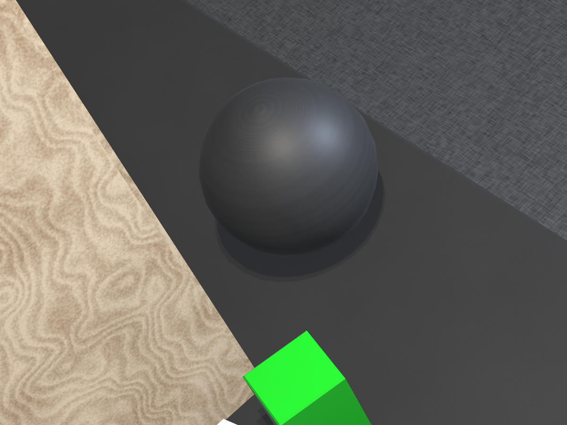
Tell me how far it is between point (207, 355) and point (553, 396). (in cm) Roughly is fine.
about 13 centimeters
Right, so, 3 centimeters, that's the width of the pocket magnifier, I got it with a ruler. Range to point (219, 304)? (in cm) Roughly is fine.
about 59 centimeters
